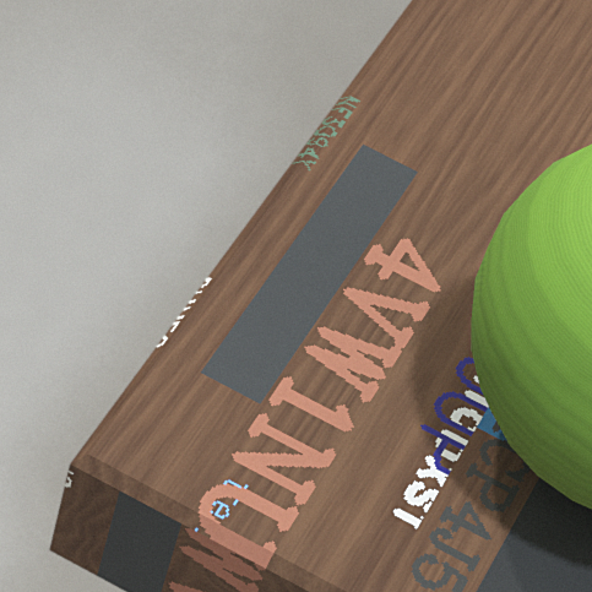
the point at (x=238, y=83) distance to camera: 148 centimetres.
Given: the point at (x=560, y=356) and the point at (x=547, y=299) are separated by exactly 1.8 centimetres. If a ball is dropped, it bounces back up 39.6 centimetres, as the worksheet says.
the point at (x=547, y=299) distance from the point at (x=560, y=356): 1.8 centimetres.
